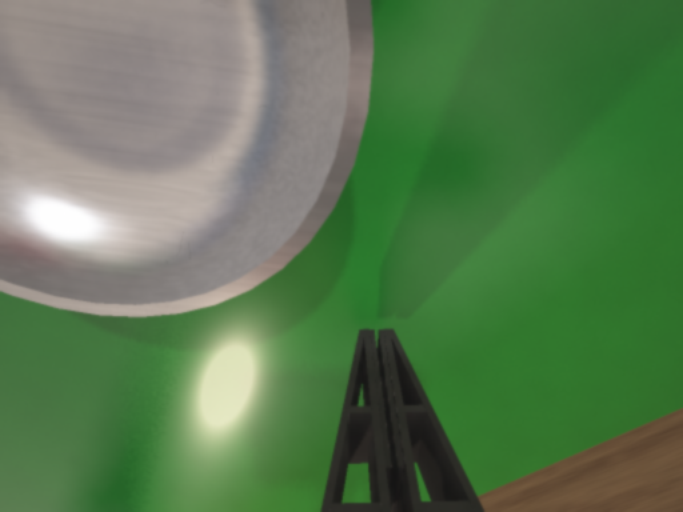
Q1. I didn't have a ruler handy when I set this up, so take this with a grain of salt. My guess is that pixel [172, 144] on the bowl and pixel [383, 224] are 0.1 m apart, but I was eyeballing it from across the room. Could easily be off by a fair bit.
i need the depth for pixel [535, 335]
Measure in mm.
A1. 109 millimeters.

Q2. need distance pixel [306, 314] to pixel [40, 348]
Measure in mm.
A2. 82 millimeters.

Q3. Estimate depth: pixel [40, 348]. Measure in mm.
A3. 113 millimeters.

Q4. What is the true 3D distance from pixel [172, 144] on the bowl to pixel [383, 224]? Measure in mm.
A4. 48 millimeters.

